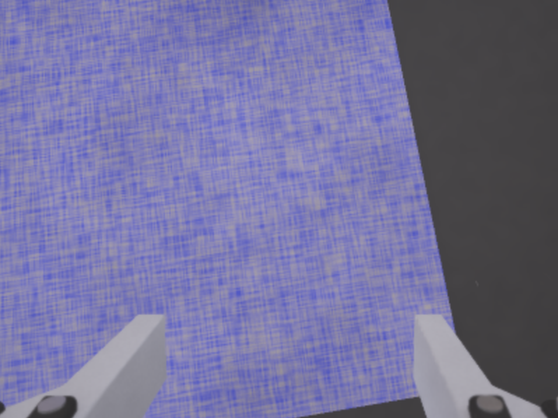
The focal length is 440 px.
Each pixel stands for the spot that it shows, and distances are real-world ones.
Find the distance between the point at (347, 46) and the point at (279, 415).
approximately 20.5 centimetres

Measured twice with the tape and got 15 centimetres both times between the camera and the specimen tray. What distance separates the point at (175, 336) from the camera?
approximately 25.1 centimetres

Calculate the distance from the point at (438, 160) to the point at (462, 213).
approximately 3.2 centimetres

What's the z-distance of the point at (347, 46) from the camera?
approximately 25.1 centimetres

